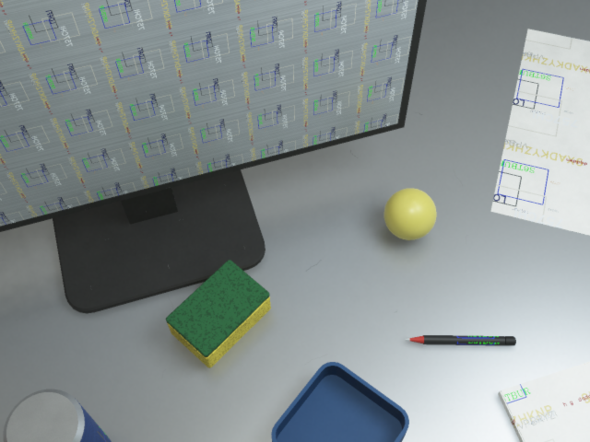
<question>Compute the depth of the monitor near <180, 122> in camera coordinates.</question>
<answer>70.6 cm.</answer>
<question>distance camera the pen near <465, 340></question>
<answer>76.4 cm.</answer>
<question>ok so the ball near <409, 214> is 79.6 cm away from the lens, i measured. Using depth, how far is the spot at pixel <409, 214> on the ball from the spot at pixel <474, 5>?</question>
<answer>39 cm.</answer>
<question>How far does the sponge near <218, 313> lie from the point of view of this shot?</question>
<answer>75.7 cm.</answer>
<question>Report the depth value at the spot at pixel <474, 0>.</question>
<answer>103.2 cm.</answer>
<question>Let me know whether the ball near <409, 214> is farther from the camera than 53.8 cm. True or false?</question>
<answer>True.</answer>
